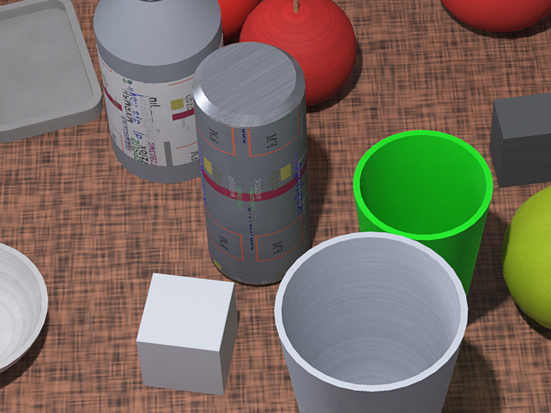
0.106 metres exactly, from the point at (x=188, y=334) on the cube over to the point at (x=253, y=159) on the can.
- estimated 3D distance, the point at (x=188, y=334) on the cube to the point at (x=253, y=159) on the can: 0.106 metres.
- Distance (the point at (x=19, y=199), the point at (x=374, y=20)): 0.266 metres.
